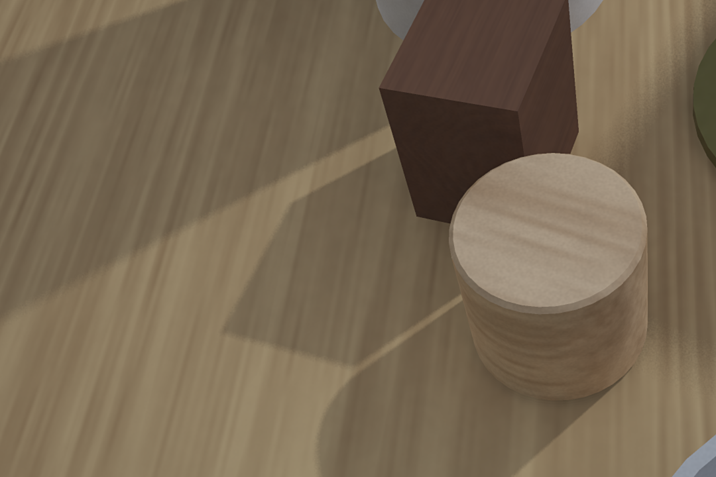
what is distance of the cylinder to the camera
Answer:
22.4 centimeters.
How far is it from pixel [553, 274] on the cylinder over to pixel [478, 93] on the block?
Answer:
4.7 centimeters.
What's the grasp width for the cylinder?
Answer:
4.1 centimeters.
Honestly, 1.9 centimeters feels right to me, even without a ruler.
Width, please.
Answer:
4.1 centimeters.
